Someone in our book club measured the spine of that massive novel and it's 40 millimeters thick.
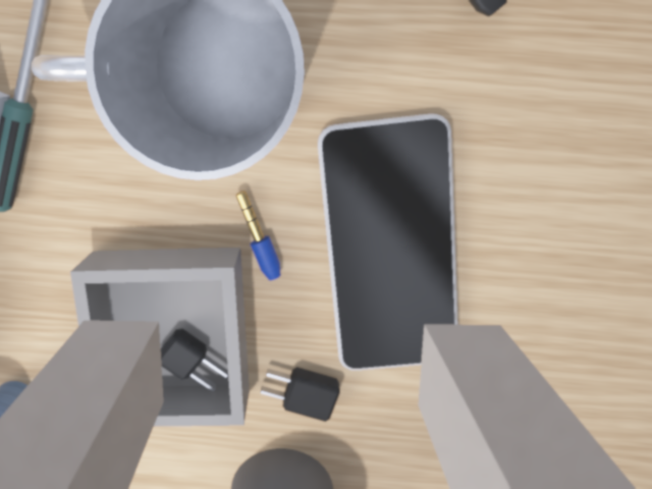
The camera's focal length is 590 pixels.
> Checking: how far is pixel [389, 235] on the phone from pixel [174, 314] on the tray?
136 millimeters
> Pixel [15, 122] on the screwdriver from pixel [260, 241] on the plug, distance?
145 millimeters
